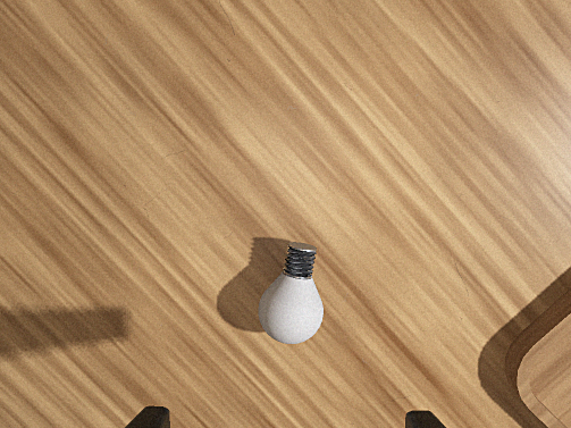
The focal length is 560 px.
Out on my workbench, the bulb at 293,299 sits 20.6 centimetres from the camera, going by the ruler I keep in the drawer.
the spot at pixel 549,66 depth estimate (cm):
21.3
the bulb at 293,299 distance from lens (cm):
20.6
